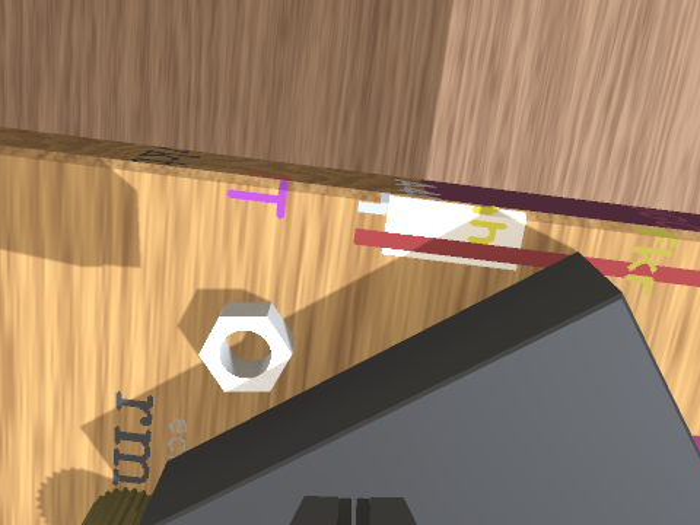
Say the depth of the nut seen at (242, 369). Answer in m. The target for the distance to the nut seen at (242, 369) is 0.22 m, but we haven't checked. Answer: 0.18 m
